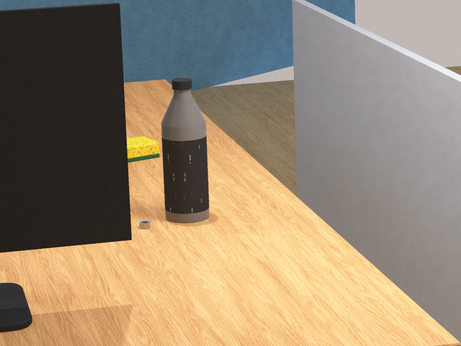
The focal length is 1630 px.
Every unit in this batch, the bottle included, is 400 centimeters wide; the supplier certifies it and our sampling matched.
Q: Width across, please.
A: Roughly 7 centimeters. The 400 centimeters figure must have the wrong number or unit.
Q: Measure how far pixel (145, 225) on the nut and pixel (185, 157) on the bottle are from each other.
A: roughly 12 centimeters
